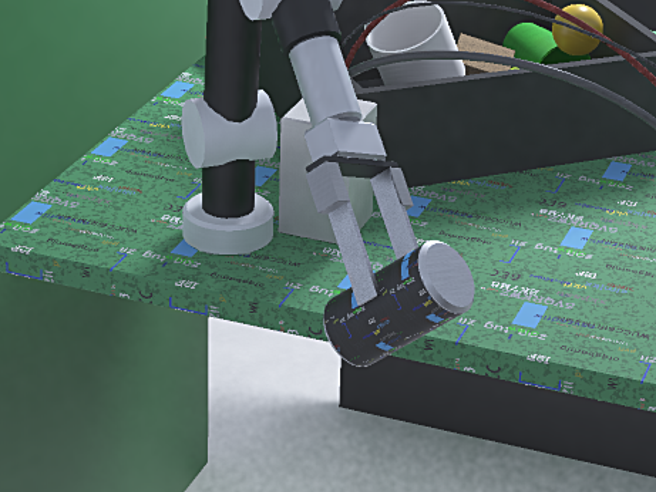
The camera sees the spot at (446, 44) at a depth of 2.22 meters.
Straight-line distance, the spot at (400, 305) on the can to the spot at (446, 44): 0.62 meters.
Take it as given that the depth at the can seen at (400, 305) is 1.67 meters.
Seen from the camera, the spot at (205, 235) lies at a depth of 2.06 meters.
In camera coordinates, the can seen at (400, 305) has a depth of 1.67 meters.
